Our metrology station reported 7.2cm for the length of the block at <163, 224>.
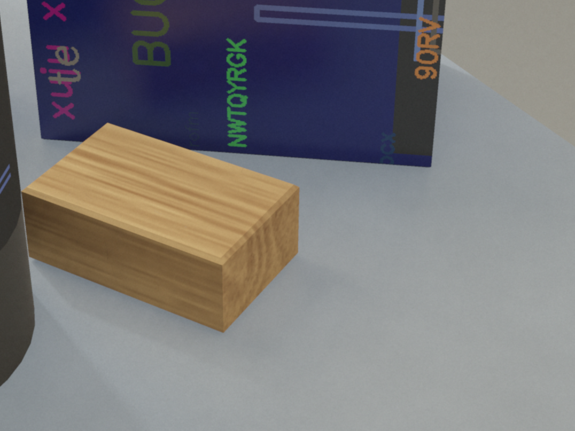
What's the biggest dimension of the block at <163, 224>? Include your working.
Actual size = 7.2 cm (as stated)
No estimate is needed, so the answer is 7.2 cm.
